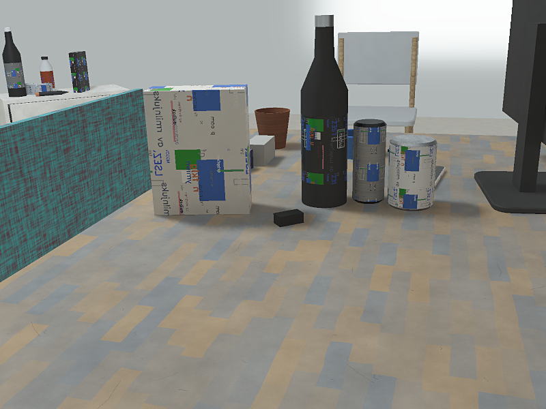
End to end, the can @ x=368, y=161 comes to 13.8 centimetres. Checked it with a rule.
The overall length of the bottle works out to 30.2 centimetres.
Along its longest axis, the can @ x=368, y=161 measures 13.8 centimetres.
